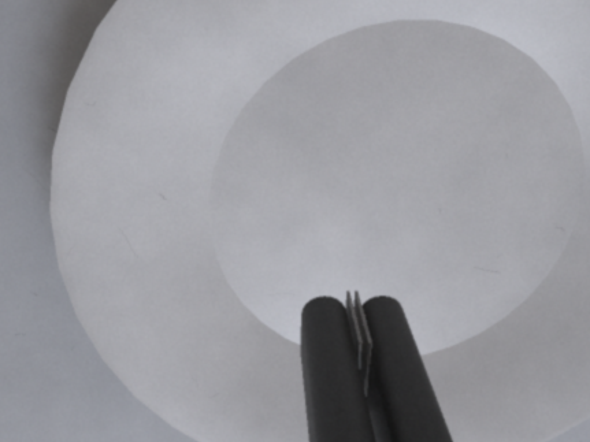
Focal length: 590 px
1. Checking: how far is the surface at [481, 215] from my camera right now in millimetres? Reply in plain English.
219 mm from the camera.
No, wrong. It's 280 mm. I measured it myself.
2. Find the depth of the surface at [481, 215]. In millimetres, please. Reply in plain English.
That's 280 mm.
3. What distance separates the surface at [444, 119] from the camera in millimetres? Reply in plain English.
256 mm.
